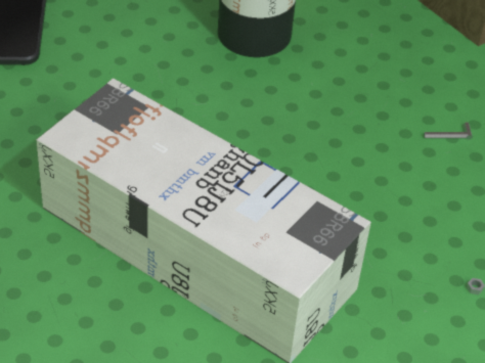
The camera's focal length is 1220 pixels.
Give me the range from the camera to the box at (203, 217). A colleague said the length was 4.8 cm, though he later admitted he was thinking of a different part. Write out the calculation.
True span ≈ 22.4 cm
Edge pixels: (59, 121), (344, 302)
Span in pixels = √((344 - 59)² + (302 - 121)²) = 338 px
Distance from the camera = focal length × true span / span in pixels = 1220 × 22.4 / 338 = 80.9 cm
